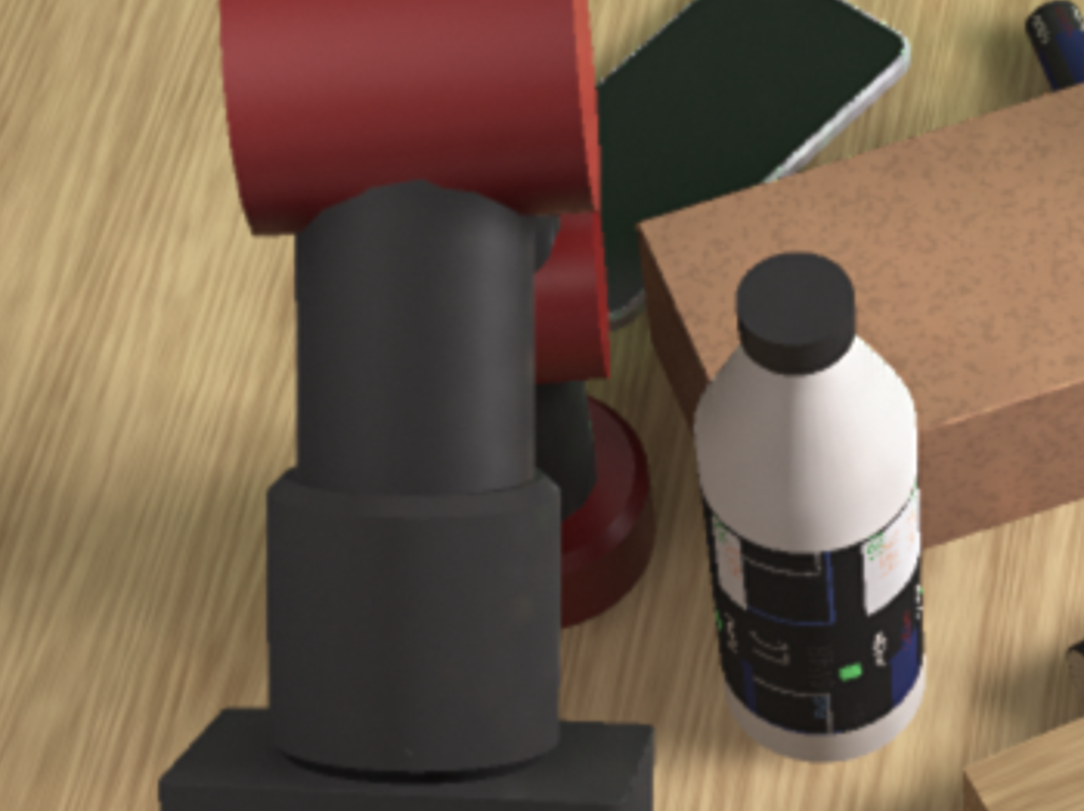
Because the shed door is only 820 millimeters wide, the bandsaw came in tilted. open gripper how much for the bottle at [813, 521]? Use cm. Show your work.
Distance ≈ 98.7 cm
Edge pixels: (705, 512), (918, 502)
Size in pixels = √((918 − 705)² + (512 − 502)²) = 213 px
Focal length ≈ 3740 px
Actual size = distance × size in pixels ÷ focal length = 98.7 × 213 ÷ 3740 = 5.6 cm
